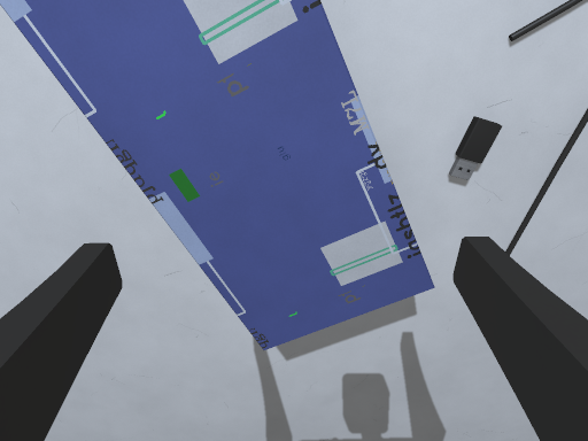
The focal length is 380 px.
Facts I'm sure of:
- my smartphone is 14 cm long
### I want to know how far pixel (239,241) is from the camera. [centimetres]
roughly 18.9 cm

